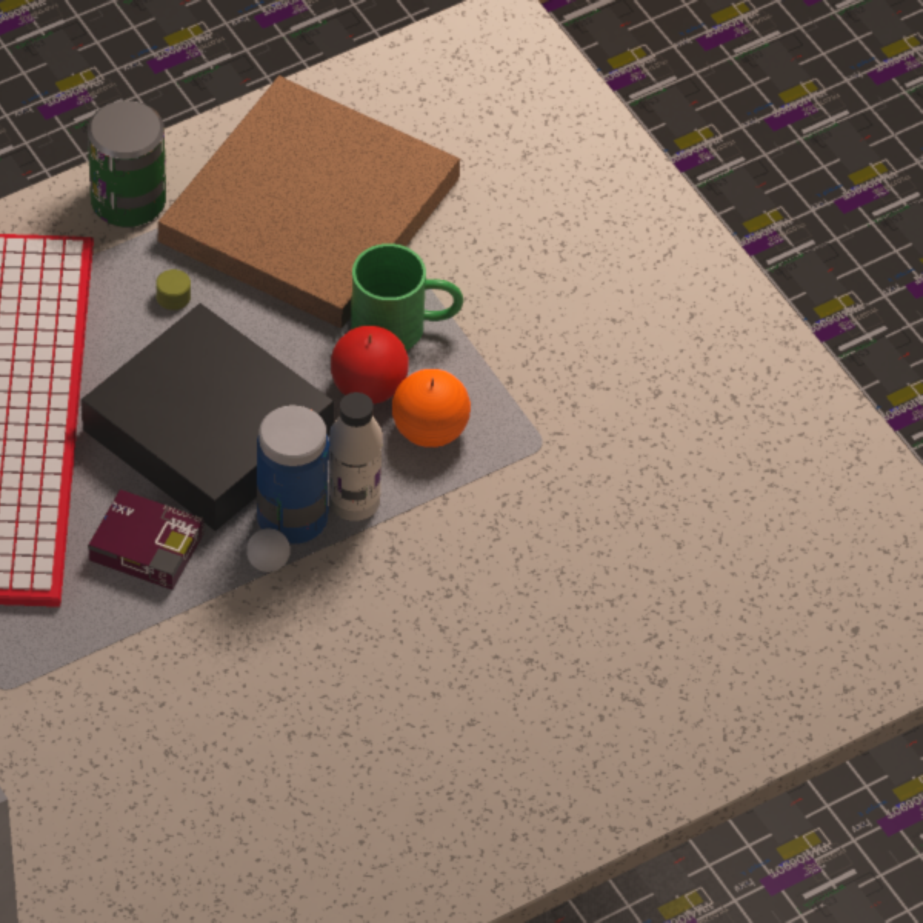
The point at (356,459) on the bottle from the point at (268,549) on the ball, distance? about 0.12 metres
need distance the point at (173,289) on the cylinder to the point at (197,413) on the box about 0.17 metres
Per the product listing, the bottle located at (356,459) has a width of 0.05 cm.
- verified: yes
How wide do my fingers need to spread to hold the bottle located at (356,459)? That 0.05 cm doesn't fit this picture. I'd estimate 0.05 metres.
